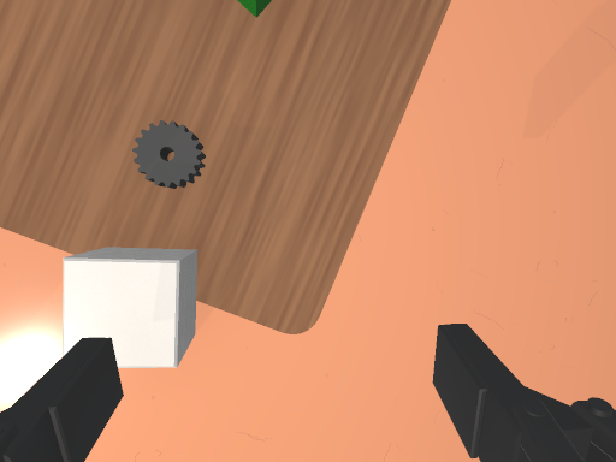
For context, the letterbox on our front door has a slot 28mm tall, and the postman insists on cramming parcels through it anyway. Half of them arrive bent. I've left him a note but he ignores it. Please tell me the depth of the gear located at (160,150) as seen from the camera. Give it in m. About 0.167 m.
